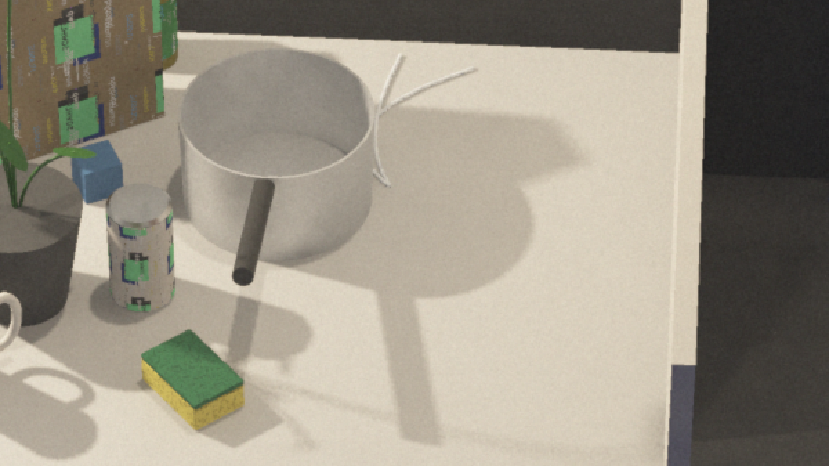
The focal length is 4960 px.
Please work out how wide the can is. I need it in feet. 0.2
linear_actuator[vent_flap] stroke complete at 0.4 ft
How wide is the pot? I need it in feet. 0.6
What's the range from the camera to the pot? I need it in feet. 16.8
